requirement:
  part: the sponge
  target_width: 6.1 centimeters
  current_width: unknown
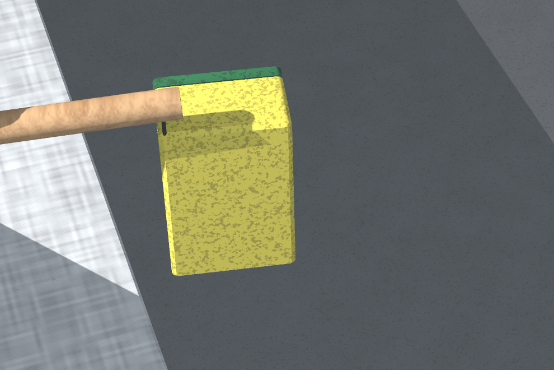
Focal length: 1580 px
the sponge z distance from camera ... 68.1 centimeters
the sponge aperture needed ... 5.6 centimeters
